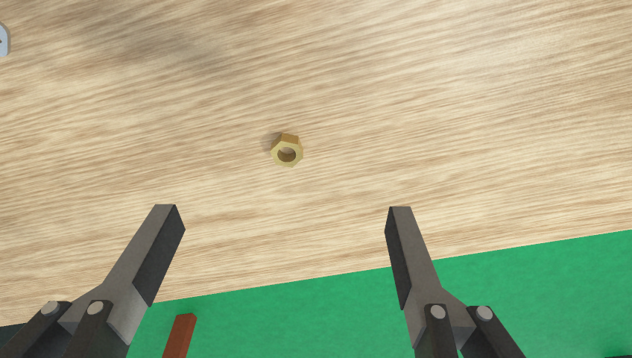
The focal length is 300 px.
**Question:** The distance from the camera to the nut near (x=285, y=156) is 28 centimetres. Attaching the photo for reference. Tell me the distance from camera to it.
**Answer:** It's 28 centimetres, as stated.

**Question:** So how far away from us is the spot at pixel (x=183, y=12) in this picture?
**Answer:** Depth: 20.9 centimetres.

